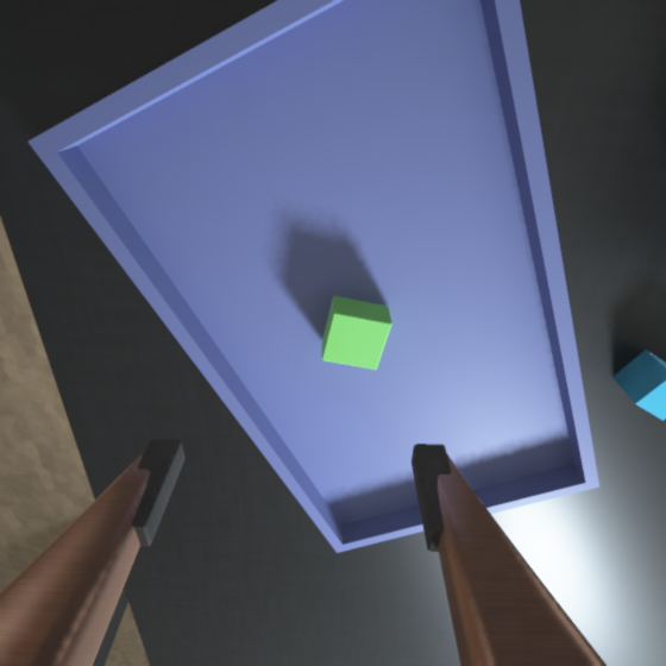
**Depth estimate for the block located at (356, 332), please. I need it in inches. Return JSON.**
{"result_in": 8.7}

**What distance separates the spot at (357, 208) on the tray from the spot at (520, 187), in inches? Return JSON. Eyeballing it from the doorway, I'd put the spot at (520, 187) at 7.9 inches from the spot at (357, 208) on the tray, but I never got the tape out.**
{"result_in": 2.9}

